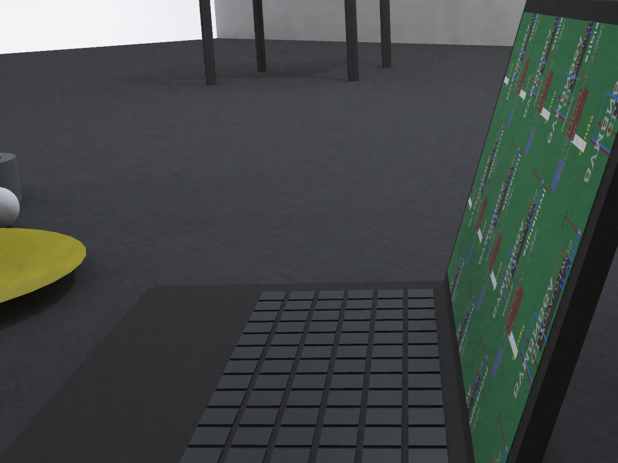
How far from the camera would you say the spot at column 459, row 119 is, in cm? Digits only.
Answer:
142
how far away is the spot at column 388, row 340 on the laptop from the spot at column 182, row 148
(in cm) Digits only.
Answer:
84.4
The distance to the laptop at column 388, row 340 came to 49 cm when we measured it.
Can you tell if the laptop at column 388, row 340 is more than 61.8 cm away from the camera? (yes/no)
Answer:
No
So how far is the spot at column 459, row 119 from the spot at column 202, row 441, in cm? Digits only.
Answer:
111.3
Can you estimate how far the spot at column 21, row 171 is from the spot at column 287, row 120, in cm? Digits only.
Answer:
50.6
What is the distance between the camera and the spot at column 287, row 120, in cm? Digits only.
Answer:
152.5
